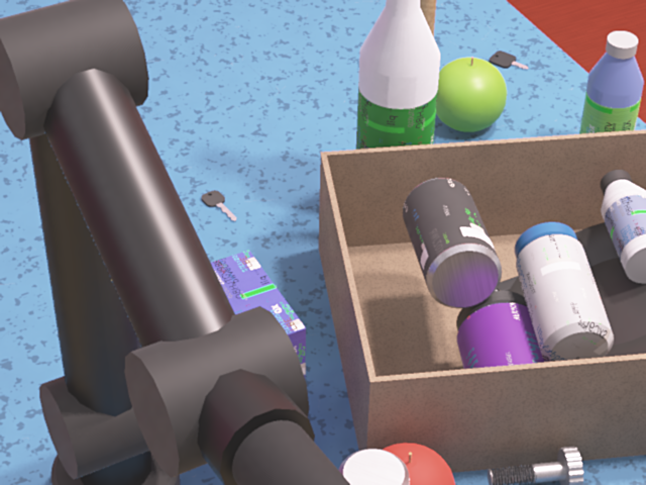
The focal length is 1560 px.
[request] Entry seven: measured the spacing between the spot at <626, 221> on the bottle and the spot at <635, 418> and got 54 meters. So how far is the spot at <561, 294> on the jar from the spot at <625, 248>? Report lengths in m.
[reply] I'd say 0.13 meters.
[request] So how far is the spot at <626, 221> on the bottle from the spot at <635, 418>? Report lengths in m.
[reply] 54 meters can't be right. It looks like about 0.2 meters.
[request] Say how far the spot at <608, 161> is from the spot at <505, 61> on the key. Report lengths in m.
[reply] My estimate is 0.31 meters.
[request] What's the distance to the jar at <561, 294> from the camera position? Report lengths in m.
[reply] Roughly 1.3 meters from the viewpoint.
